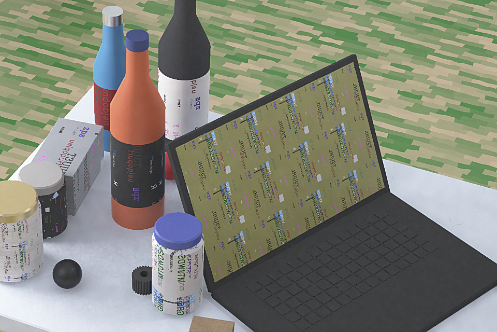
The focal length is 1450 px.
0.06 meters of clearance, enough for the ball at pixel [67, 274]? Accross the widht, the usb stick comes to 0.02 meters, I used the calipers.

yep

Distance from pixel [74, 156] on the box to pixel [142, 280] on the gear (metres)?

0.24 meters

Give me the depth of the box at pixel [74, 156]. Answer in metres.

2.07 meters

